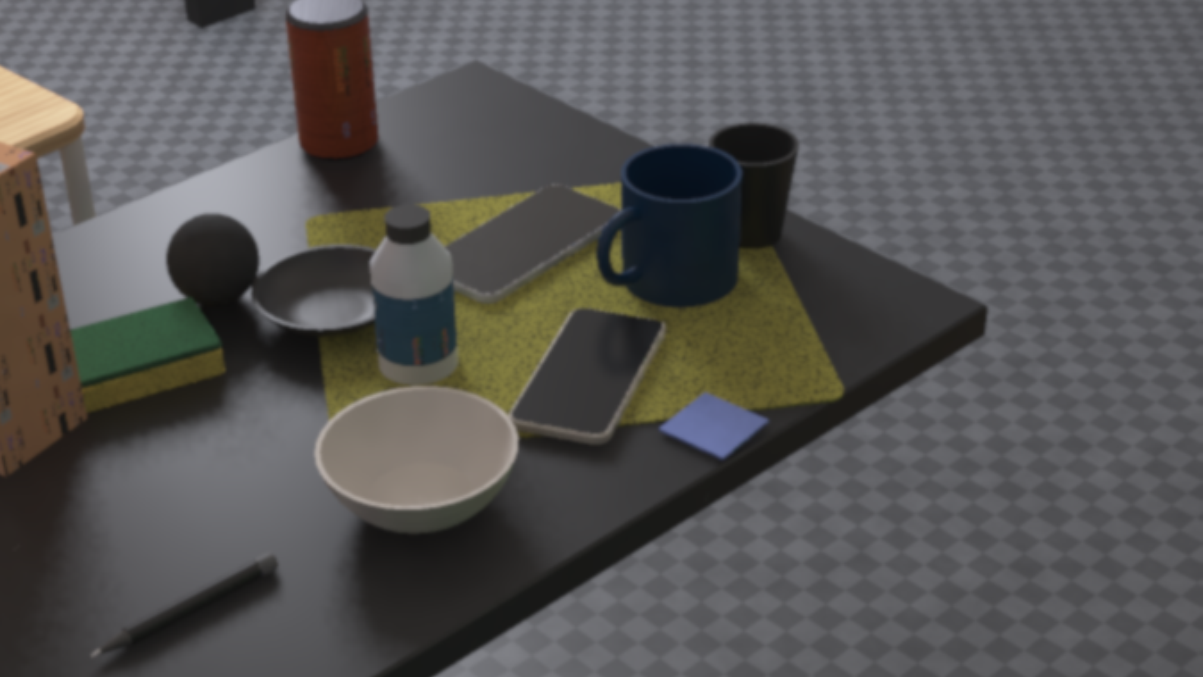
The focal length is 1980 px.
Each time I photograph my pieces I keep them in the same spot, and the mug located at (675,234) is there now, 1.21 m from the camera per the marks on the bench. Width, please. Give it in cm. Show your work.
Depth: about 121.0 cm (as stated)
Opposite edges: (606, 222), (740, 227)
Apparent size = sqrt((740 - 606)^2 + (227 - 222)^2) = 134 px
Real size = depth * apparent size / focal length = 121.0 * 134 / 1980 = 8.2 cm
